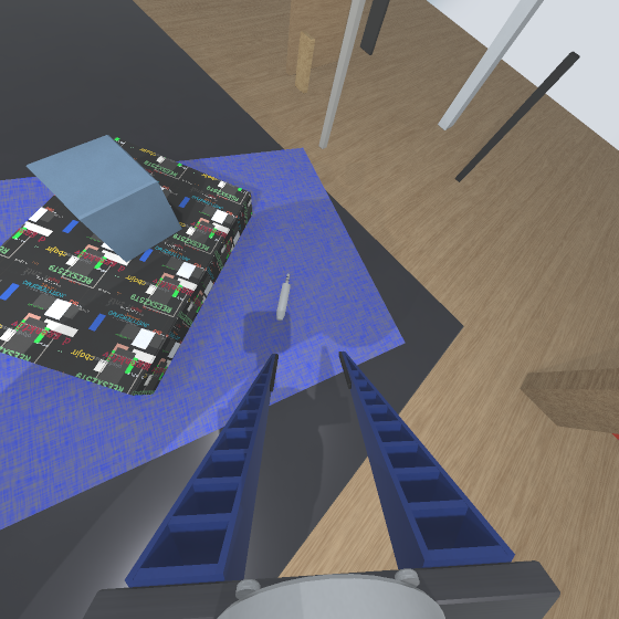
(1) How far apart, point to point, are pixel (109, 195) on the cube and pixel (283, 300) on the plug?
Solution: 15.6 cm
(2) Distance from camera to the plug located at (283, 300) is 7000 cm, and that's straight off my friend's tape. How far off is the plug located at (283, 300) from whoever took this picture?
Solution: That 7000 cm doesn't fit this picture. I'd estimate 24.1 cm.
